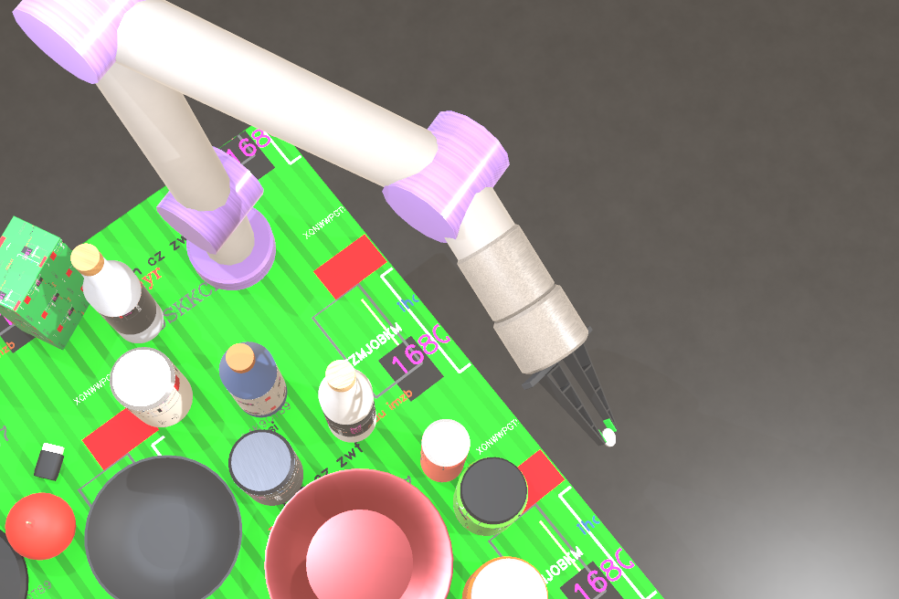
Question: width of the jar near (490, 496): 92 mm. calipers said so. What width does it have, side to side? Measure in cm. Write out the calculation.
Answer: Physical span: about 9.2 cm (from the question)
No estimate is needed, so the answer is 9.2 cm.
